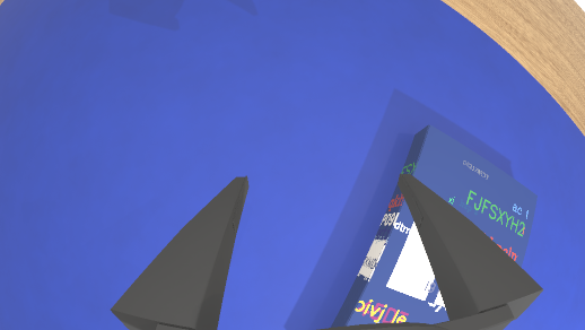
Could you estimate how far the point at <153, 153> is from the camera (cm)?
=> 24.7
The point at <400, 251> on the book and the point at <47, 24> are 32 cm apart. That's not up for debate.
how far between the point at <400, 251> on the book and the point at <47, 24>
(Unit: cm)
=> 32
